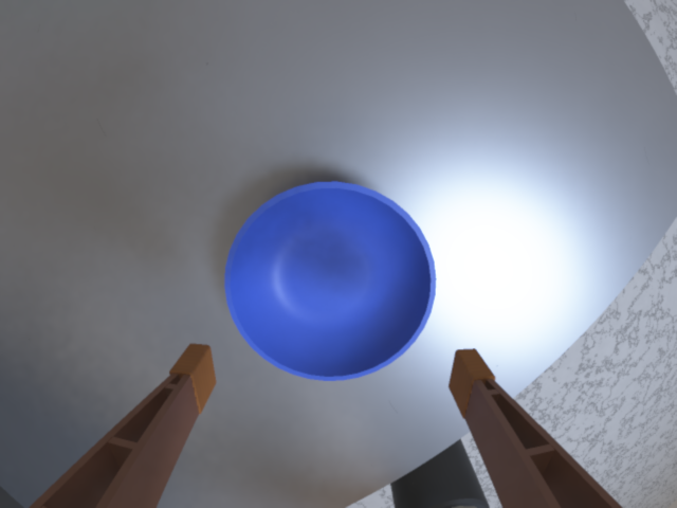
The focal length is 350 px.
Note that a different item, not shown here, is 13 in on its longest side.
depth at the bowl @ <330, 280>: 8 in
